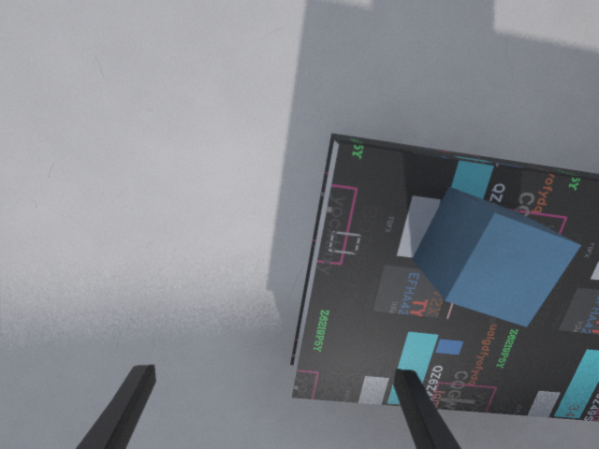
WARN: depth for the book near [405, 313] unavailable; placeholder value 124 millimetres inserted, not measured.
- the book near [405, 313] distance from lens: 192 millimetres
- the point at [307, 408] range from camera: 245 millimetres
